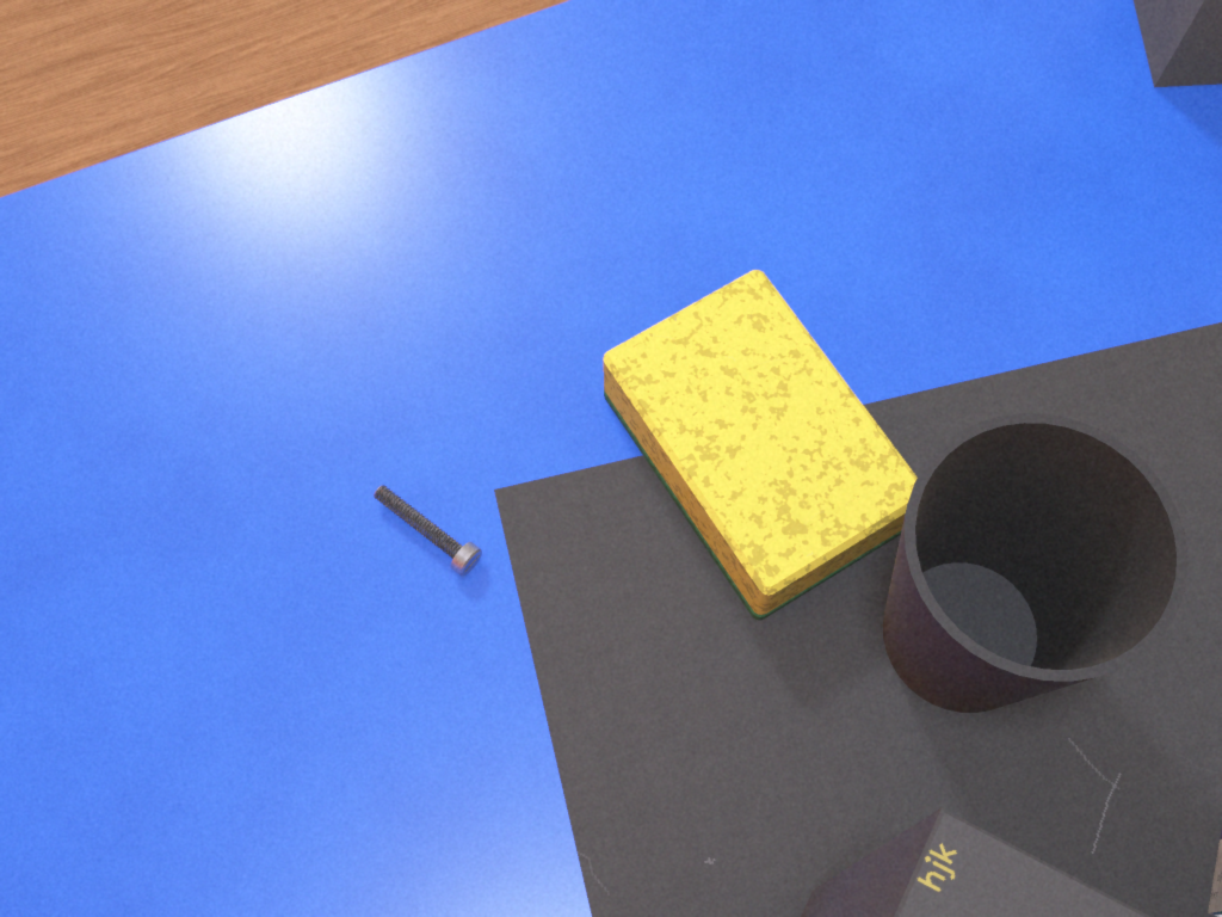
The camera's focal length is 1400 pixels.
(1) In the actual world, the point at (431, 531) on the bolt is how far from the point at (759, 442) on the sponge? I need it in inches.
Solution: approximately 4.5 inches
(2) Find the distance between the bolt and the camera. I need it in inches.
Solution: approximately 18.8 inches
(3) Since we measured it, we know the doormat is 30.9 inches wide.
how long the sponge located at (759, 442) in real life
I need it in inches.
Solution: approximately 4 inches
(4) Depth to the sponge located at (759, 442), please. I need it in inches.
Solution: approximately 18.1 inches
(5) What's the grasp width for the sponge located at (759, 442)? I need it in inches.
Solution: approximately 2.7 inches
